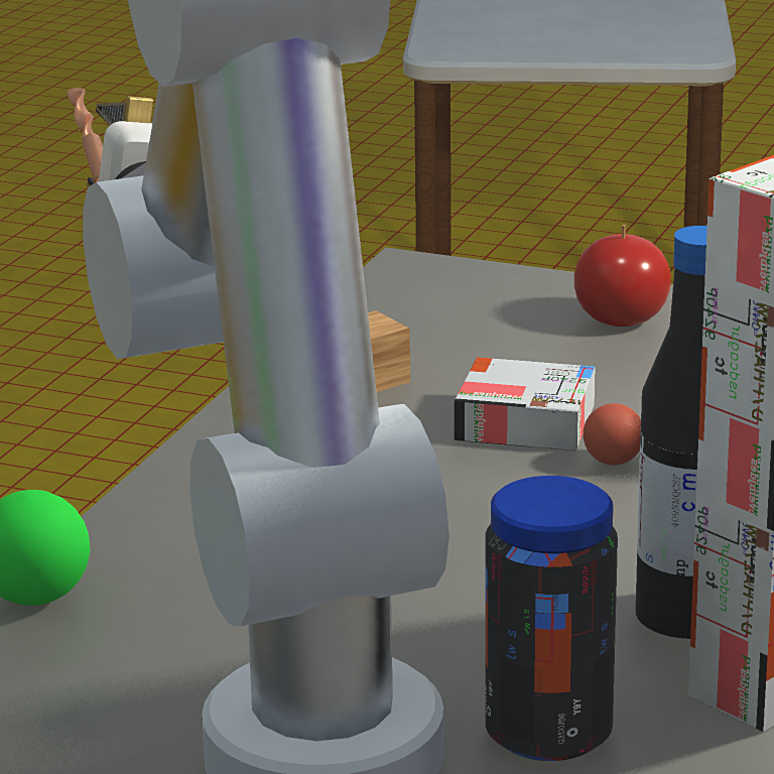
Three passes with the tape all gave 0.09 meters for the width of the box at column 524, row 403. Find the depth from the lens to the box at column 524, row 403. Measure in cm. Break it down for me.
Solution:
Real size = 9.0 cm (from the question)
Opposite edges: (456, 398), (591, 409)
Apparent size = √((591 - 456)² + (409 - 398)²) = 135 px
Focal length ≈ 2480 px
Depth = focal length × real size / apparent size = 2480 × 9.0 / 135 = 165.3 cm
